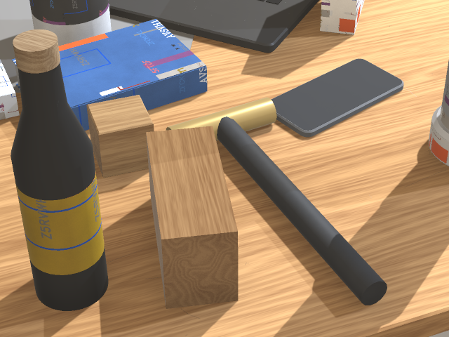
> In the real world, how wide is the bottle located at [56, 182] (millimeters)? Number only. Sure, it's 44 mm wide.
44
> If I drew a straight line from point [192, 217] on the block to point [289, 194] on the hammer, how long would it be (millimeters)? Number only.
97
